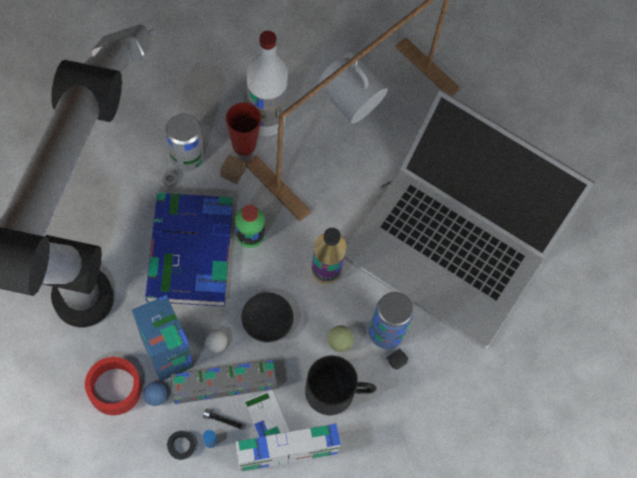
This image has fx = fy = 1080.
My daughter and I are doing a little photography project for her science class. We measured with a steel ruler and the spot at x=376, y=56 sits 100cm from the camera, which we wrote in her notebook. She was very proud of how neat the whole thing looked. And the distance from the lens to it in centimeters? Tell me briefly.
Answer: Based on your figure, 100cm.
